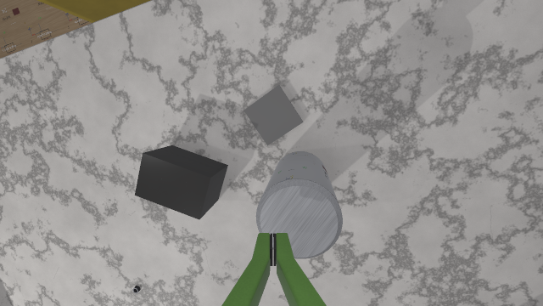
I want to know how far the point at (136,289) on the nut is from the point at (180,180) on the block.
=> Approx. 249 mm.
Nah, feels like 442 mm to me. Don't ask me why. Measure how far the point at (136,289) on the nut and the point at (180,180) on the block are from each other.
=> Approx. 249 mm.
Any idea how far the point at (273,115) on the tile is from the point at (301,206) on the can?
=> Approx. 135 mm.
